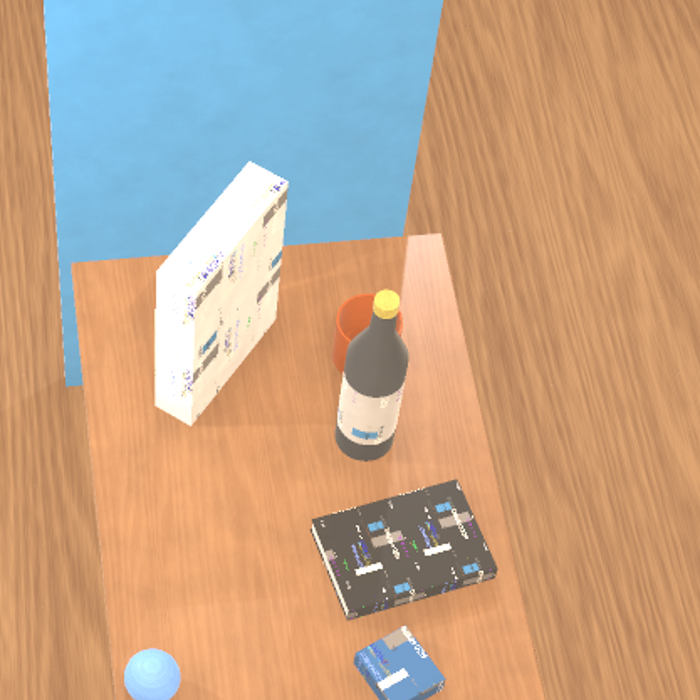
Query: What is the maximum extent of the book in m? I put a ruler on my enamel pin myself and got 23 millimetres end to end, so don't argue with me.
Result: 0.2
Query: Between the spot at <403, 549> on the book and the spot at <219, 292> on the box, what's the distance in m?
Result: 0.39
